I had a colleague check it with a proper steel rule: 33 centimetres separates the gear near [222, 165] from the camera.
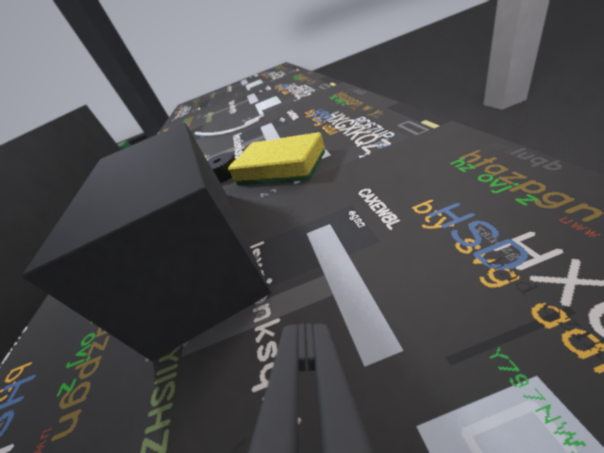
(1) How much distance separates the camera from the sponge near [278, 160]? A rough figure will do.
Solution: Approx. 28 centimetres.
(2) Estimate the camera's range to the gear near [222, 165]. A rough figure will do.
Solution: 33 centimetres.
